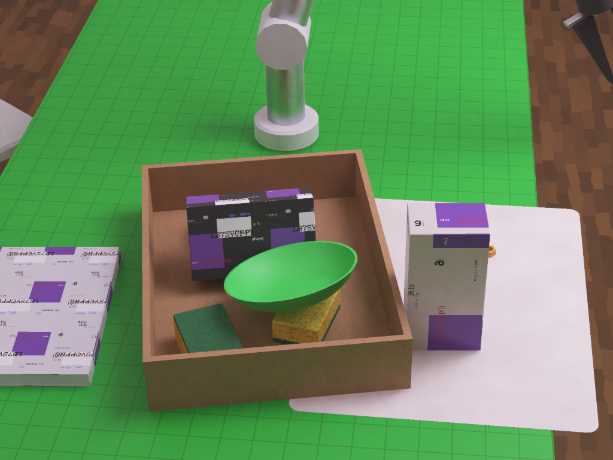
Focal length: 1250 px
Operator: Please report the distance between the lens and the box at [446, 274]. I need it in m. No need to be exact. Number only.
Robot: 1.4
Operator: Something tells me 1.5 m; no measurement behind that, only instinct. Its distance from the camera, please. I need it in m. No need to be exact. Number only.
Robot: 1.4
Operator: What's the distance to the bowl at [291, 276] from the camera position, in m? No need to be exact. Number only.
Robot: 1.6
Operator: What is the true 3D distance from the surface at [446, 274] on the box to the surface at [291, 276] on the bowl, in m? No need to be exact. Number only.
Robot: 0.2
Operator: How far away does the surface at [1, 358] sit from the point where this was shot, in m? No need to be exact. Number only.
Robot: 1.5
